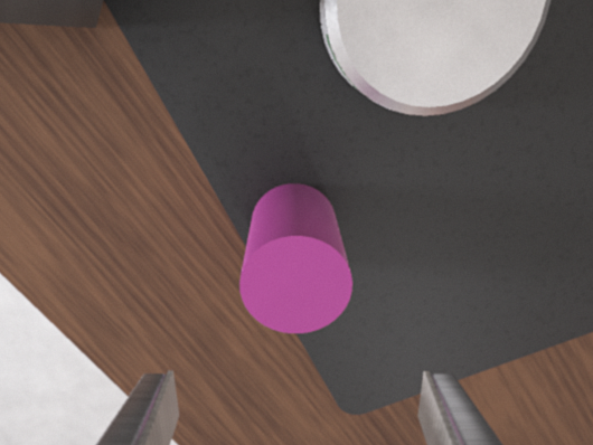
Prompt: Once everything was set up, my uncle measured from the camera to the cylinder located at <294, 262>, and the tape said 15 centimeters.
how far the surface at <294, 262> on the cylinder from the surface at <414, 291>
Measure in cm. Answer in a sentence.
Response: In the real scene, the surface at <294, 262> on the cylinder and the surface at <414, 291> are separated by 9.6 centimeters, point to point.

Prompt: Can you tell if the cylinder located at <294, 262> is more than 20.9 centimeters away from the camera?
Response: Nope

